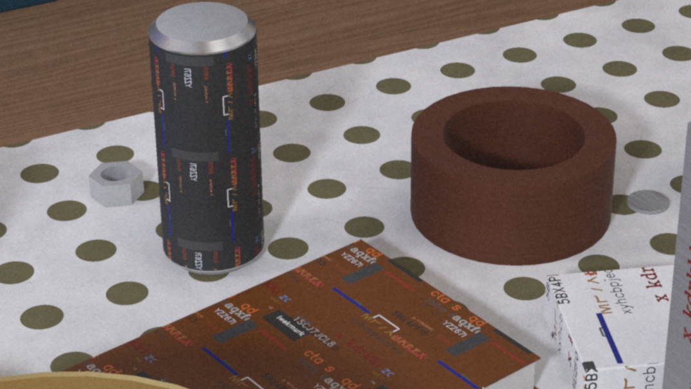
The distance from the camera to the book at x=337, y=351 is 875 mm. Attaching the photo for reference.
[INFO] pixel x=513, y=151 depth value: 1042 mm.
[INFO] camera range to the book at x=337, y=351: 875 mm.
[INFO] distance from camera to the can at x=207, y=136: 920 mm.
